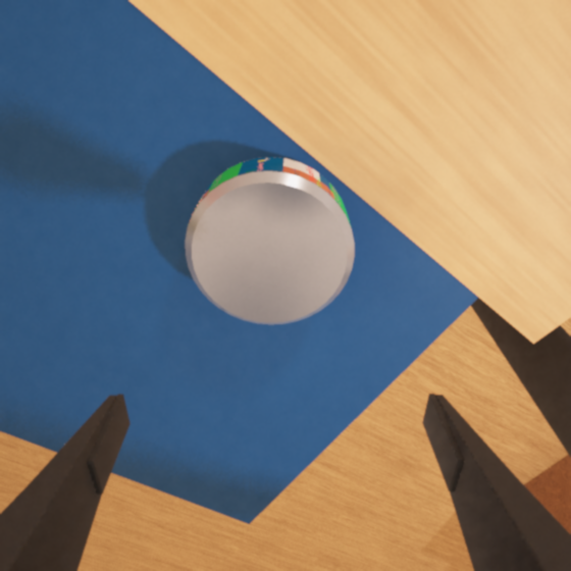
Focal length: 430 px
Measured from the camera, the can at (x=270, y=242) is 8 in away.
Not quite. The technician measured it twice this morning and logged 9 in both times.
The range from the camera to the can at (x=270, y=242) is 9 in.
